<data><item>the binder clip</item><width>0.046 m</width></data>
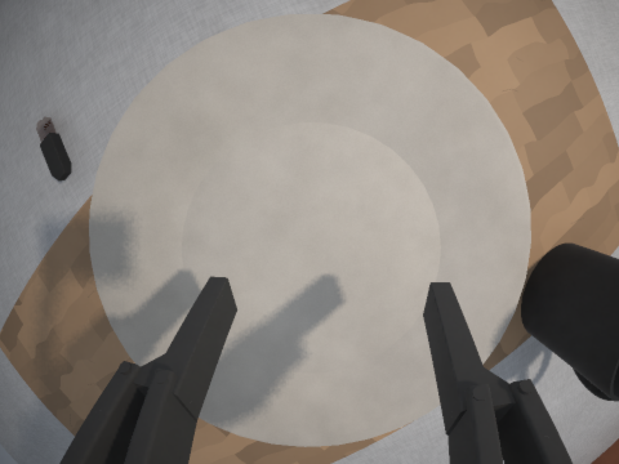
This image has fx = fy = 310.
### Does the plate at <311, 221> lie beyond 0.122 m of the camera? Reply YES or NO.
YES

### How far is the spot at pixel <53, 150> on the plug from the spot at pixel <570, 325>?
about 0.342 m

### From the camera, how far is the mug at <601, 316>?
about 0.11 m

